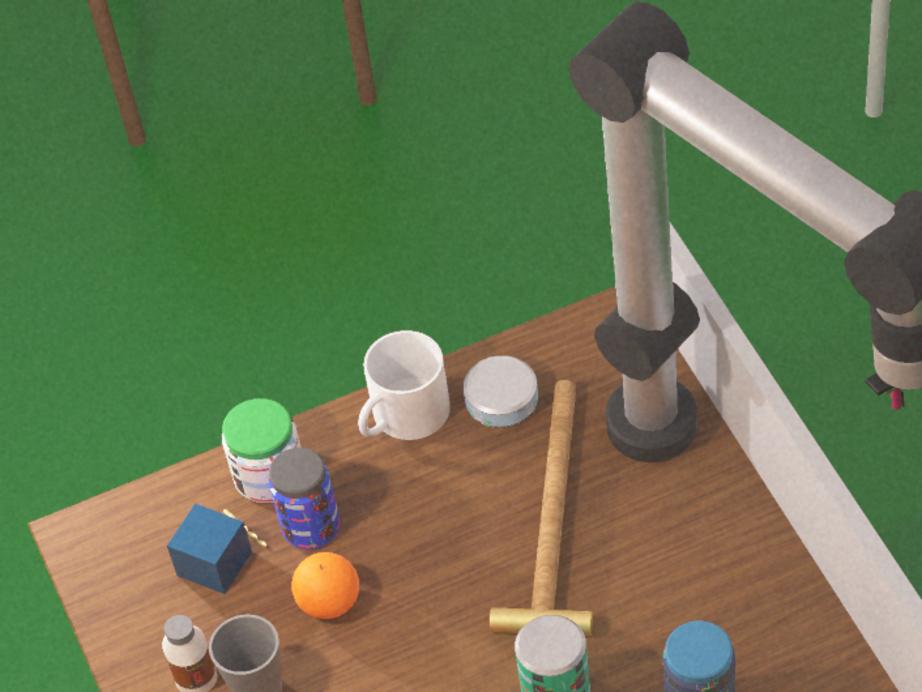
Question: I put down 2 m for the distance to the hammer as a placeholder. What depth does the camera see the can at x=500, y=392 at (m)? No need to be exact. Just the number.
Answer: 2.9

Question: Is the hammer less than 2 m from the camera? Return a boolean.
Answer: false

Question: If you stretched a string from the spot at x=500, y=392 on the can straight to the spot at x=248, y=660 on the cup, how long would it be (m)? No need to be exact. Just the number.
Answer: 0.4

